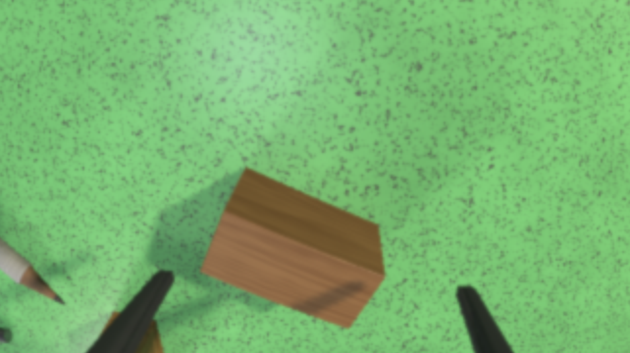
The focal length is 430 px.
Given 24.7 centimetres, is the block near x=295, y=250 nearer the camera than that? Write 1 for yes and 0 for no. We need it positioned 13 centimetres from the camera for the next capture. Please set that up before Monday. 1
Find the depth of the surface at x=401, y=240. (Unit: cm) 22.6
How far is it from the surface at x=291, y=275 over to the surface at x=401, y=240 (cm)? 7.1
